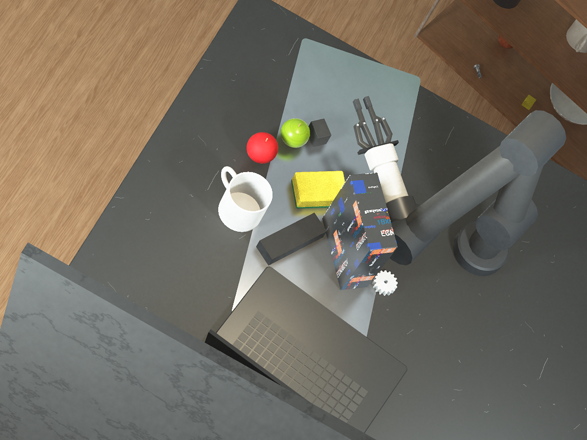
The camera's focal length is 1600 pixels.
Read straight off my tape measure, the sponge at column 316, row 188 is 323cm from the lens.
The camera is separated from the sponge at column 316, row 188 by 323cm.
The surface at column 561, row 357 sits 325cm from the camera.
